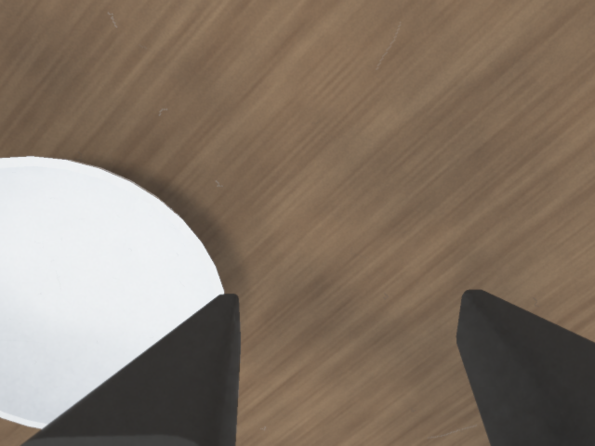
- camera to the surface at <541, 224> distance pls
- roughly 22.6 cm
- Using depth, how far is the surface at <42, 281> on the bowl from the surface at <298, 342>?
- roughly 10.1 cm
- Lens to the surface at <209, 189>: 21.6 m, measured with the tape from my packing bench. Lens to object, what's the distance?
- It looks closer to 21.6 cm, so I'd double-check that 21.6 m.
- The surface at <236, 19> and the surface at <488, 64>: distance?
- roughly 8.1 cm
